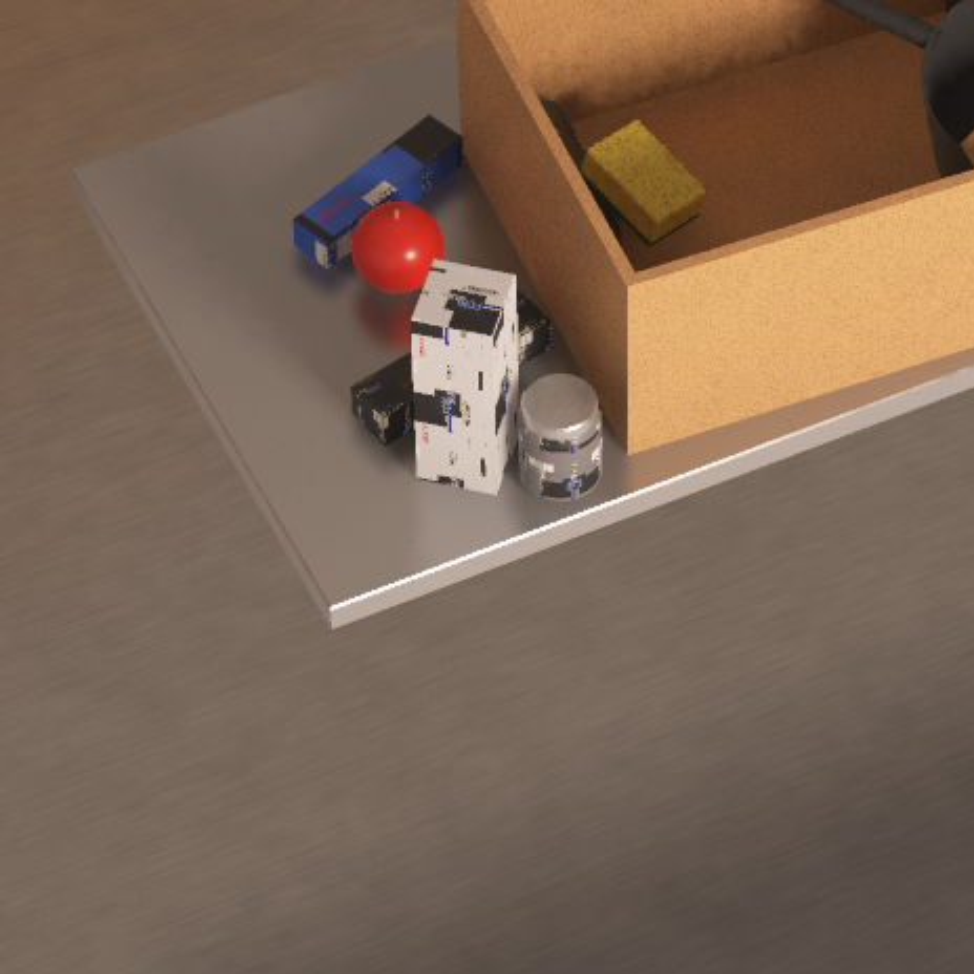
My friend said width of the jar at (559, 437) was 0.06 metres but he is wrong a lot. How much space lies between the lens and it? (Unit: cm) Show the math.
Actual span ≈ 7.0 cm
Opposite edges: (519, 437), (601, 437)
Span in pixels = 601 - 519 = 82 px
Focal length ≈ 5990 px
Distance = focal length · actual span / span in pixels = 5990 · 7.0 / 82 = 511.3 cm
